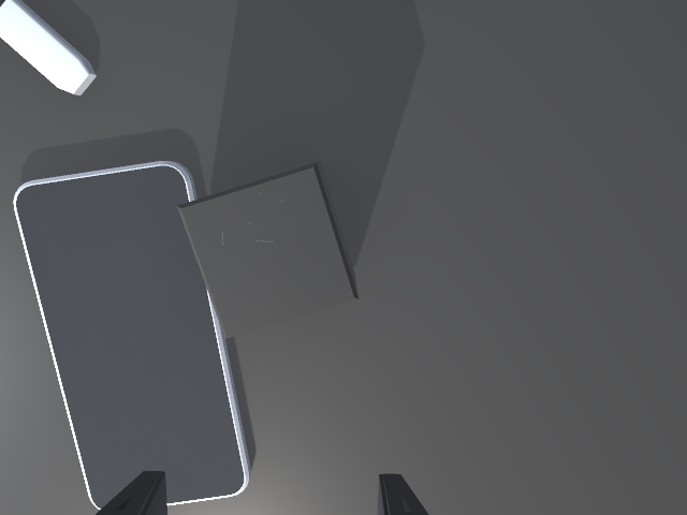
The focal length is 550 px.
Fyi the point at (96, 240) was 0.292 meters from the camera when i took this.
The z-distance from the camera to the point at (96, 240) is 0.292 meters.
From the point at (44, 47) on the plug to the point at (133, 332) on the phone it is 0.151 meters.
